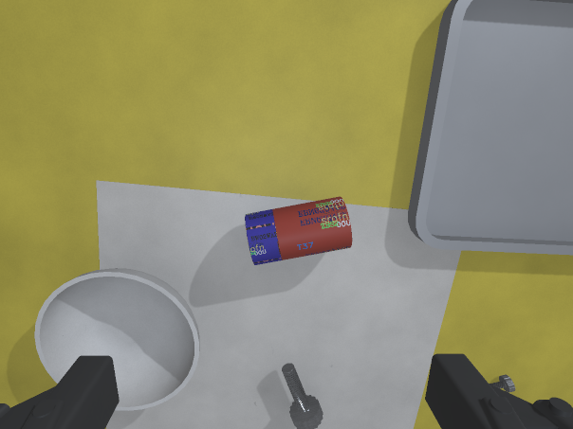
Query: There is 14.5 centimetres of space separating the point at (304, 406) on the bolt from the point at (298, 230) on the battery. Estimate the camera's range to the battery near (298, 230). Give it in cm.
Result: 19.2 centimetres.
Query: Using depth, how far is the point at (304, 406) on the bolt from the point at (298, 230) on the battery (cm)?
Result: 14.5 centimetres.
